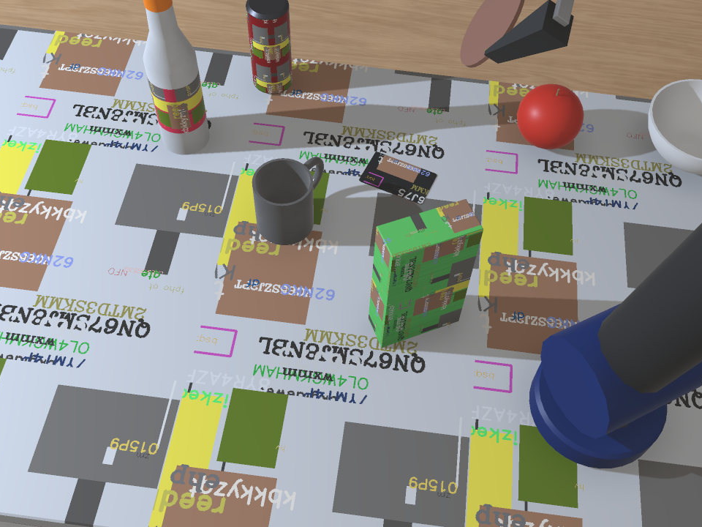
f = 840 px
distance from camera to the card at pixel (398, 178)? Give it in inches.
41.5

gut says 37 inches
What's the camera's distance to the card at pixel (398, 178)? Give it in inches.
41.5

